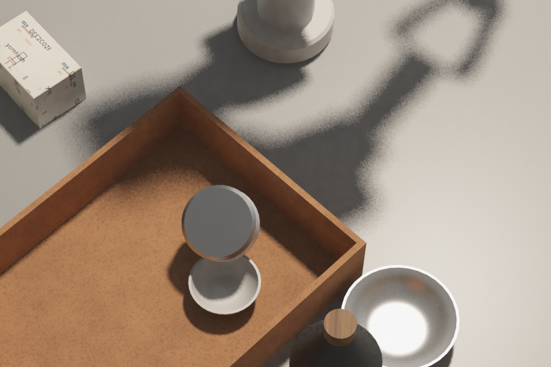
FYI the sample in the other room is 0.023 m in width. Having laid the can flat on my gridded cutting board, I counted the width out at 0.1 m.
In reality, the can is 0.1 m wide.
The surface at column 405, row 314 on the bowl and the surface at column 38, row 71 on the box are 0.6 m apart.
